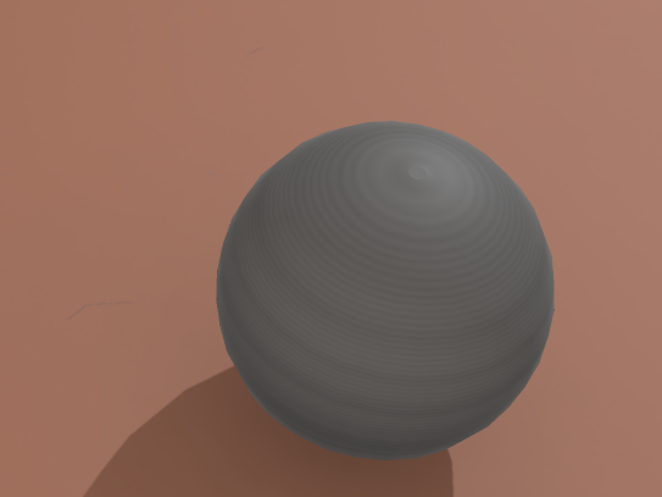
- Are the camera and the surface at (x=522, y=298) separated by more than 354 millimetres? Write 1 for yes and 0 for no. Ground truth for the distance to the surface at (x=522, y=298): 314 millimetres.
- 0
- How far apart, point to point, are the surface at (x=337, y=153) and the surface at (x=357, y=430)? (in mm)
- 29 millimetres
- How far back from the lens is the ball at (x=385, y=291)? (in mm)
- 307 millimetres
